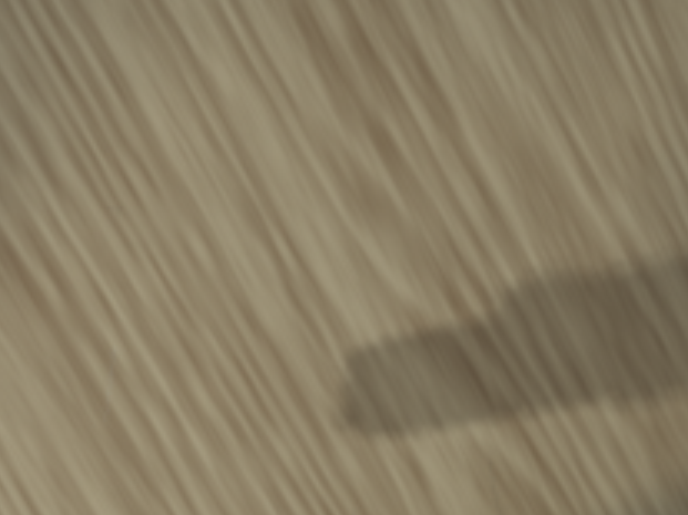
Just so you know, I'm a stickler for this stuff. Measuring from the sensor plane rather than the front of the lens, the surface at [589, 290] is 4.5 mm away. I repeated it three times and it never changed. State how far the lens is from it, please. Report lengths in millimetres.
That 4.5 mm doesn't fit this picture. I'd estimate 192 mm.
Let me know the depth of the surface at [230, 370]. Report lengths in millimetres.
180 mm.
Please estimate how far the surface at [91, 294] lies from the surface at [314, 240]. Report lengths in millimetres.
My estimate is 36 mm.
